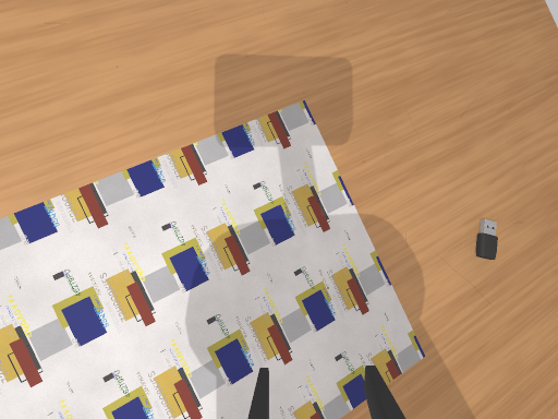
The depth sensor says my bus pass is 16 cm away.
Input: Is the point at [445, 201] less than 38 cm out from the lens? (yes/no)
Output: Yes
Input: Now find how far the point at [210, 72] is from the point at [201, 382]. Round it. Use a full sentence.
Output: A string stretched from the point at [201, 382] to the point at [210, 72] would measure 20 cm.
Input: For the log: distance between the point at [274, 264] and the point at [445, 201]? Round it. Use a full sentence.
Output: Measured in 3D, the distance from the point at [274, 264] to the point at [445, 201] is 15 cm.
